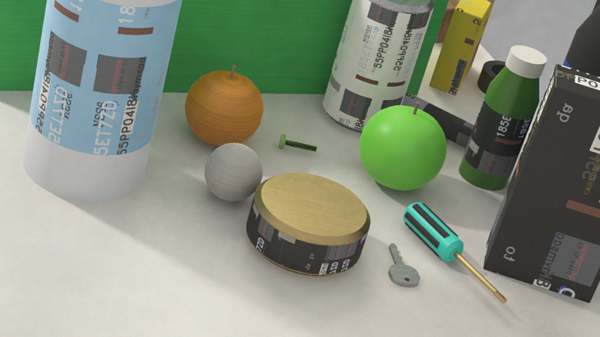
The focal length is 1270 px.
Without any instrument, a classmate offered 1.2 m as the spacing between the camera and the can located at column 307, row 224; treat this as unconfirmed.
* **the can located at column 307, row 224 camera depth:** 0.871 m.
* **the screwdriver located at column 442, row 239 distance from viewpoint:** 0.93 m.
